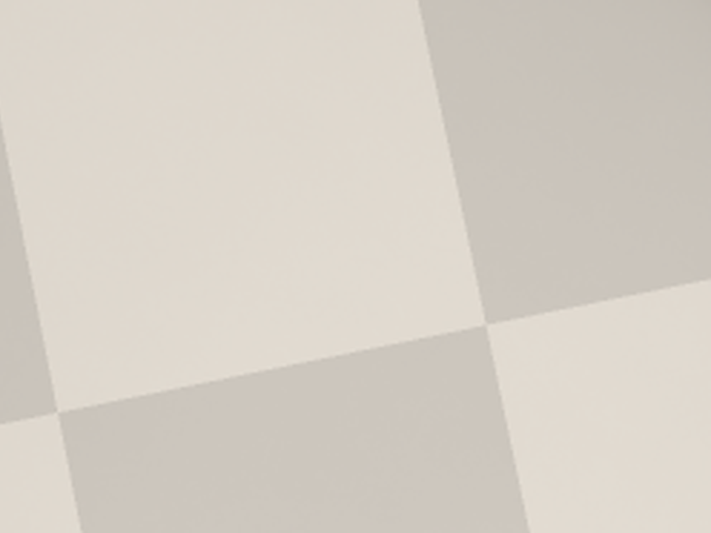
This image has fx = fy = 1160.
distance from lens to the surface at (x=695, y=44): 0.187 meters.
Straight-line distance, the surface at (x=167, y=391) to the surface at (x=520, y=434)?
0.055 meters

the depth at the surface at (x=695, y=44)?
0.187 meters

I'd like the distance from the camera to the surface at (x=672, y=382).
0.181 meters

